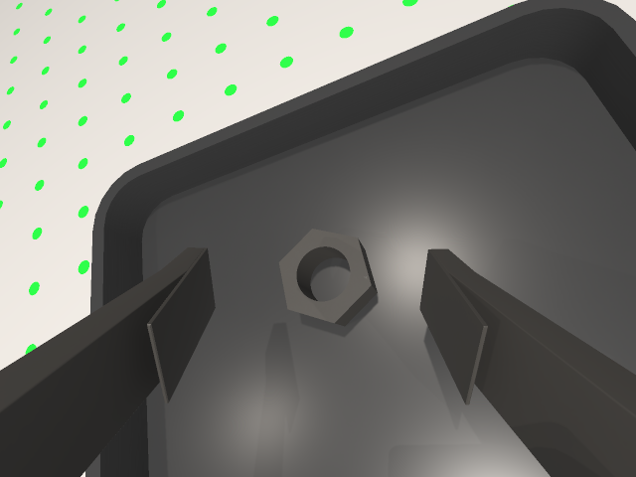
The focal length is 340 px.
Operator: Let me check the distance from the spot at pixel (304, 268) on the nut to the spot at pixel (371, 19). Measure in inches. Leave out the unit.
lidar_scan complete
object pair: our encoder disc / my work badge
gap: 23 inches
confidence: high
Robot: 6.7
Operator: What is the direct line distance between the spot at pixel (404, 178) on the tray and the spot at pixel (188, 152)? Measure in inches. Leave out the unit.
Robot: 4.6
